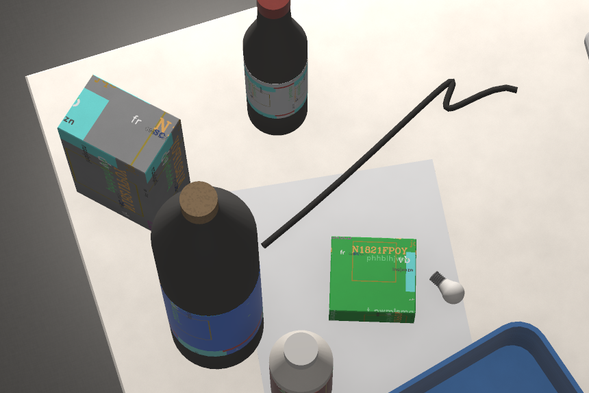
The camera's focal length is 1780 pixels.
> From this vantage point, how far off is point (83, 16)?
Somewhere near 285 cm.
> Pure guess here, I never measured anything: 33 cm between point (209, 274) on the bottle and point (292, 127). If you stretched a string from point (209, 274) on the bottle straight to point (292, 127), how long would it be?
About 34 cm, straight-line.
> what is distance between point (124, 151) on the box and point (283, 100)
Roughly 18 cm in a straight line.
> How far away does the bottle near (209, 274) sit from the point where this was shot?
About 144 cm from the camera.
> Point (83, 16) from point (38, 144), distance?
23 cm or so.
